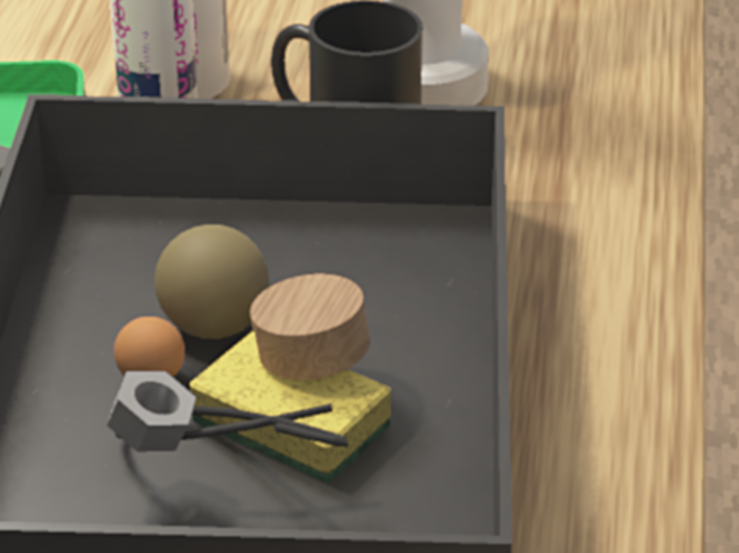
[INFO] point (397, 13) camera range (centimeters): 136.6
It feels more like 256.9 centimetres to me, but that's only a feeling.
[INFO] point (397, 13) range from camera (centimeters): 136.6
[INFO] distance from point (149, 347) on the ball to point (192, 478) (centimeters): 8.5
